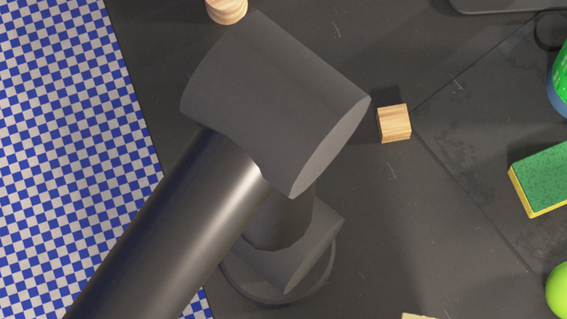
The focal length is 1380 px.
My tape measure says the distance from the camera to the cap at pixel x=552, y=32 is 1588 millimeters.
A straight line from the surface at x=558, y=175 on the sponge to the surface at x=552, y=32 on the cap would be 175 millimeters long.
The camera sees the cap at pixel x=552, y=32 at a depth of 1588 millimeters.
